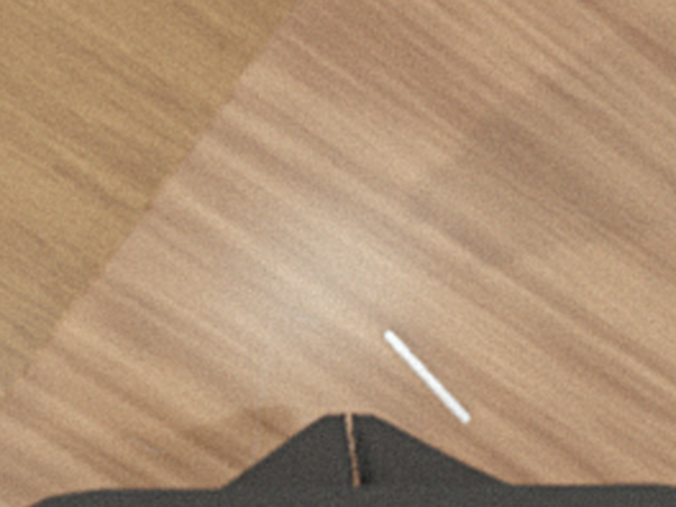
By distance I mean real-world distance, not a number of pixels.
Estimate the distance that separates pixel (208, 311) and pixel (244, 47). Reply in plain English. Pixel (208, 311) and pixel (244, 47) are 108.1cm apart.
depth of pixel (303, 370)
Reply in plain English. Pixel (303, 370) has a depth from the camera of 18.5cm.
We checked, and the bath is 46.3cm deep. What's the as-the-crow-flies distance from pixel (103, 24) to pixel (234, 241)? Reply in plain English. The vector from pixel (103, 24) to pixel (234, 241) has a length of 107.8cm.
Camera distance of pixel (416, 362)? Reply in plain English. The z-distance from the camera to pixel (416, 362) is 19.3cm.
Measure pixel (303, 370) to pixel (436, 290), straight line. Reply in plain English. The 3D distance between pixel (303, 370) and pixel (436, 290) comes to 5.2cm.
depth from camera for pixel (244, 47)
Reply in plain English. The depth of pixel (244, 47) is 115.6cm.
